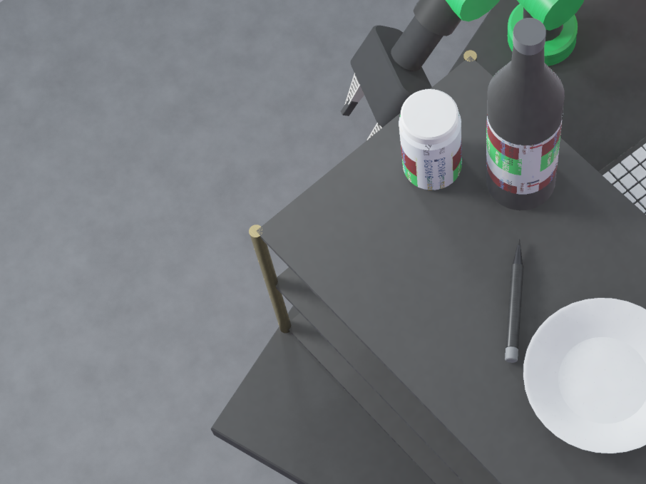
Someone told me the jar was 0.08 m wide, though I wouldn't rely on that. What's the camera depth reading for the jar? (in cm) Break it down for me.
Physical size: about 6.2 cm
Opposite edges: (400, 140), (460, 138)
Size in the image = sqrt((460 - 400)^2 + (140 - 138)^2) = 60 px
Focal length: about 1530 px
Depth = focal length * physical size / size in the image = 1530 * 6.2 / 60 = 158.1 cm
